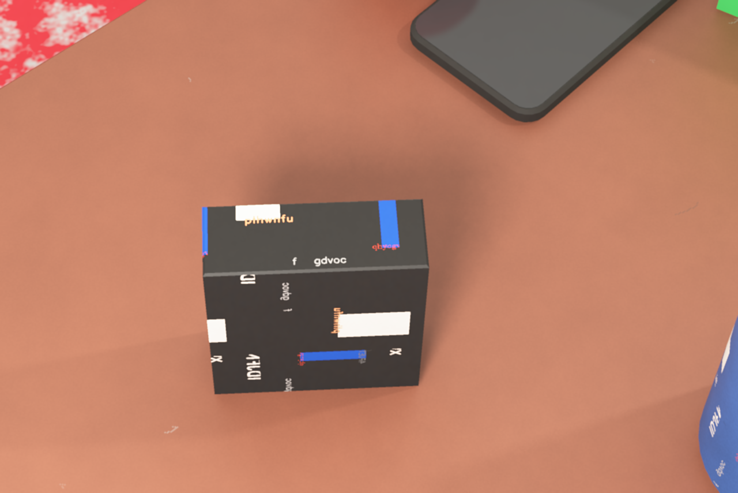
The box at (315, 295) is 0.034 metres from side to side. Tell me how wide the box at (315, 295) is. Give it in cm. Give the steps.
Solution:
True span ≈ 3.4 cm (as stated)
No estimate is needed, so the answer is 3.4 cm.
